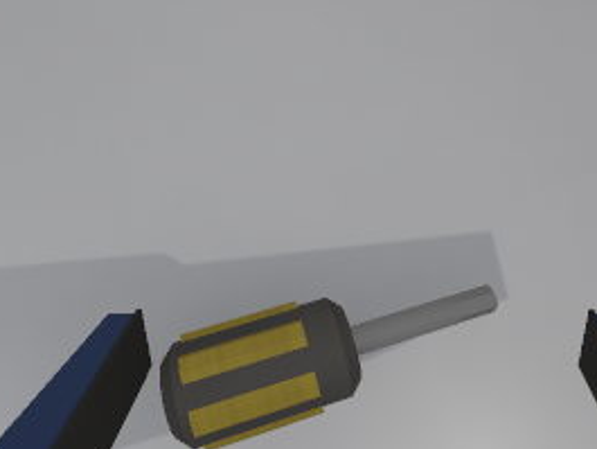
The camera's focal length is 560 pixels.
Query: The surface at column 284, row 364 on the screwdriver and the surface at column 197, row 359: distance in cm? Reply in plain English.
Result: 1.8 centimeters
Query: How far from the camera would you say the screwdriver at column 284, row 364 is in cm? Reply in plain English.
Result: About 12.1 centimeters.
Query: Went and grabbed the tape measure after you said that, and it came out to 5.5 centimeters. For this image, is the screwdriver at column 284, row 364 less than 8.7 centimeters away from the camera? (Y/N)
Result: Y
